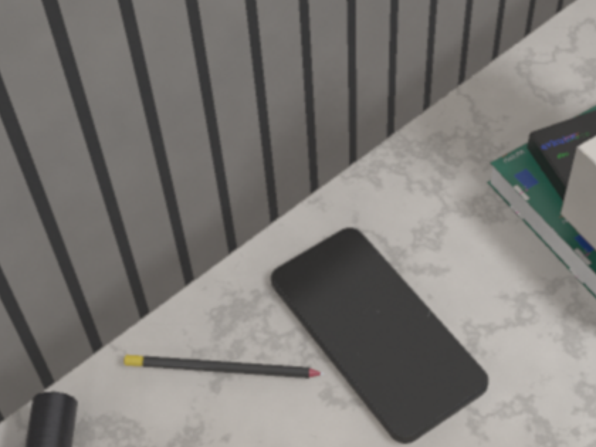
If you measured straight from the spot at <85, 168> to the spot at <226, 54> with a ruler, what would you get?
139 millimeters.
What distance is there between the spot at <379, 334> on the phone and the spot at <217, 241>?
359 millimeters.
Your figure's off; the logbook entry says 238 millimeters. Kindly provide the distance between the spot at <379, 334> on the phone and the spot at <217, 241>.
238 millimeters.
